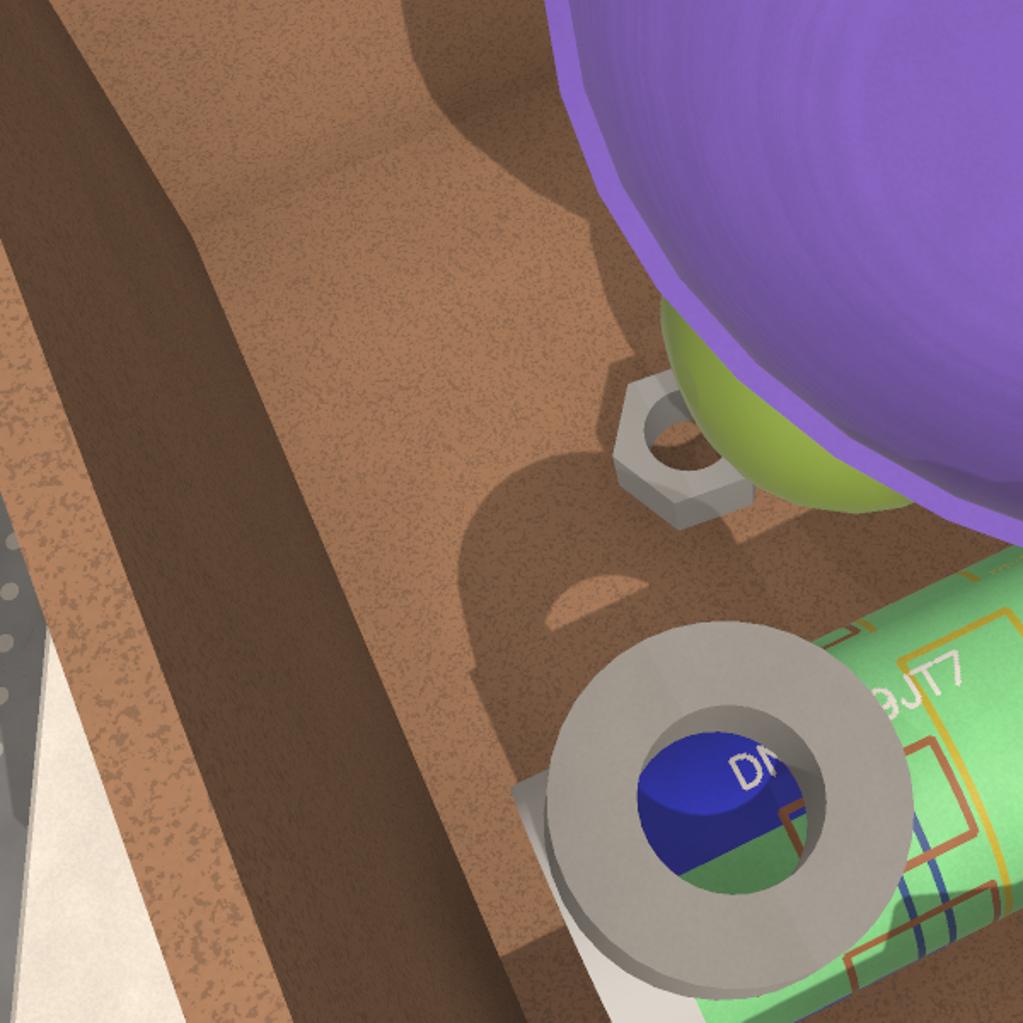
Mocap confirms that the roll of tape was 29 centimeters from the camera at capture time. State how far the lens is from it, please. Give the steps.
Depth ≈ 29.0 cm (from the question)
Answer: 29.0 cm
